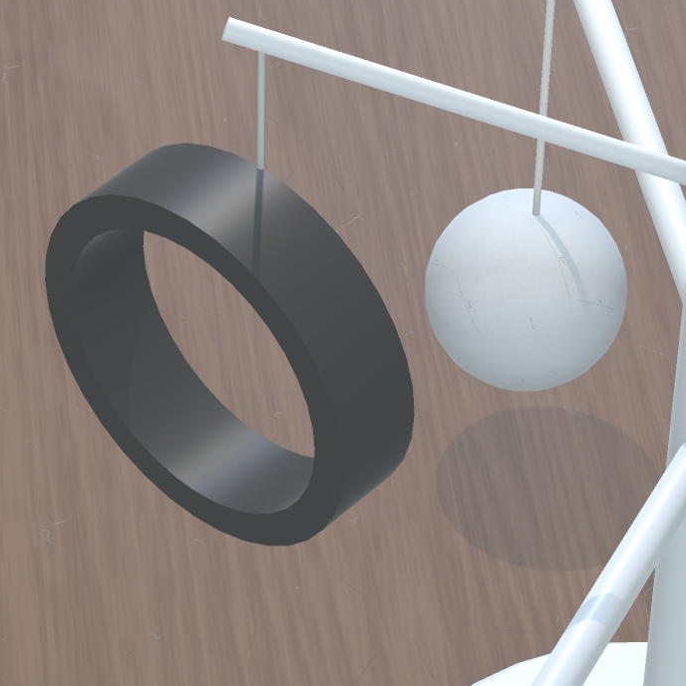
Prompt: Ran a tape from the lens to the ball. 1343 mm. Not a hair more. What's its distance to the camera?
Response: 1343 mm

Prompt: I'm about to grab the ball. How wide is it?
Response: roughly 66 mm

